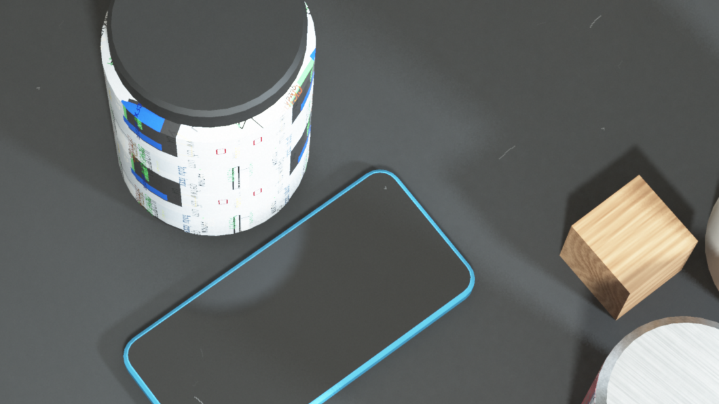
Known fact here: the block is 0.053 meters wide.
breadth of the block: 0.053 meters
